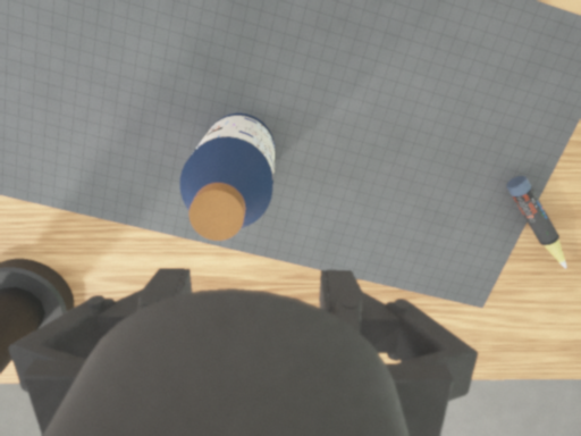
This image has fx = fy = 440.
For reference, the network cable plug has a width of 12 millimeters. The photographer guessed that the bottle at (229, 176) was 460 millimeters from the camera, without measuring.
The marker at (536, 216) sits 405 millimeters from the camera.
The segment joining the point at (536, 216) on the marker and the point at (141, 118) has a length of 364 millimeters.
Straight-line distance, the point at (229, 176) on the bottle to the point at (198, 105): 146 millimeters.
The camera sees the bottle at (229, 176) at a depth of 259 millimeters.
